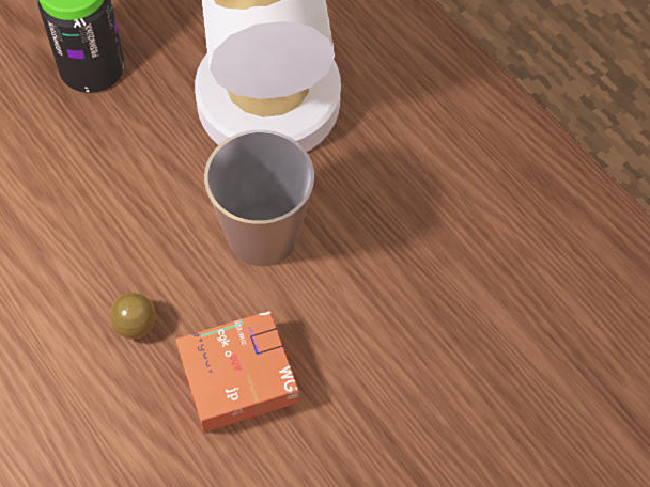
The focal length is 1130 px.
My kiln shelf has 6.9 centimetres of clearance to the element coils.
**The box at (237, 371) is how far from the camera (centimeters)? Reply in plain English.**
Roughly 93.7 centimetres from the viewpoint.

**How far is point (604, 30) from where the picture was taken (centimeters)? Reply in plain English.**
I'd estimate 225 centimetres.

